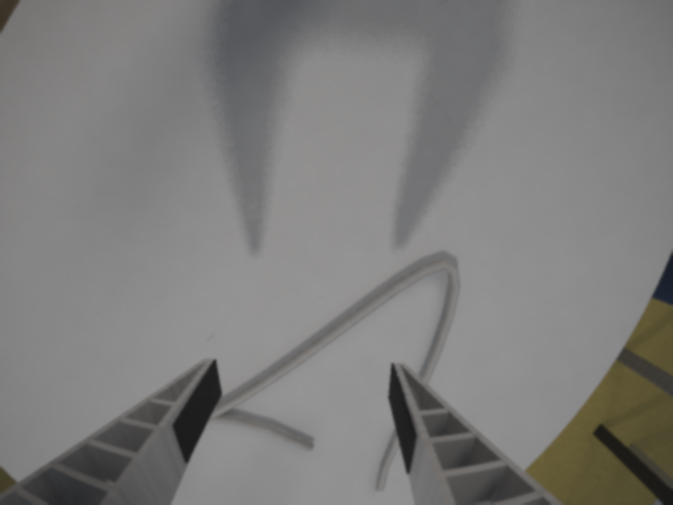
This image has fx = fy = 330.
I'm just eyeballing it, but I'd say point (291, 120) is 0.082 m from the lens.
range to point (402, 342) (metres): 0.153
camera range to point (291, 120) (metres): 0.133
